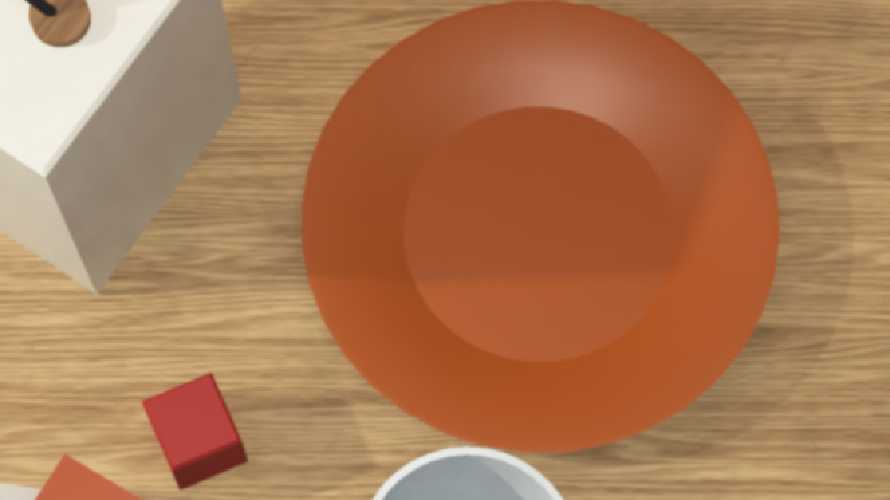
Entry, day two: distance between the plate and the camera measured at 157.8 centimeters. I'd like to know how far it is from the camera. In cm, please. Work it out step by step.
Distance ≈ 157.8 cm (your figure)
There's nothing to calculate: the depth is 157.8 cm.
